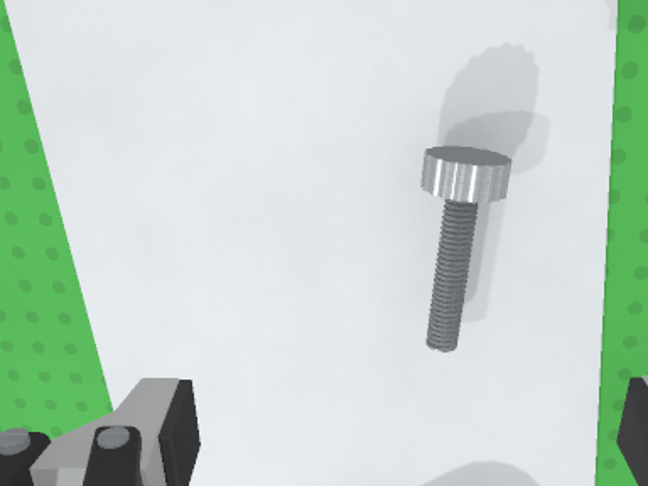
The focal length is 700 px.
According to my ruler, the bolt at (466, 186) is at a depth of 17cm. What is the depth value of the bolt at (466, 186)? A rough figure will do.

17cm

